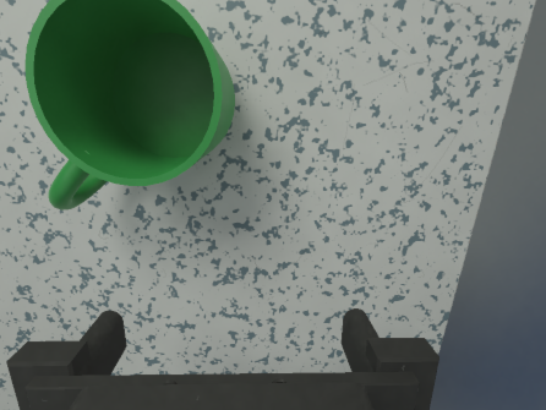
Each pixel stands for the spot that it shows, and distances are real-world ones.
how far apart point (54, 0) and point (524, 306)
125.2 cm
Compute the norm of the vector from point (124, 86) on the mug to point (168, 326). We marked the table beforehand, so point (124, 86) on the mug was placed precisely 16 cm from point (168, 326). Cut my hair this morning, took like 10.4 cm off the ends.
16 cm
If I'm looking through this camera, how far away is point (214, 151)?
21.1 cm
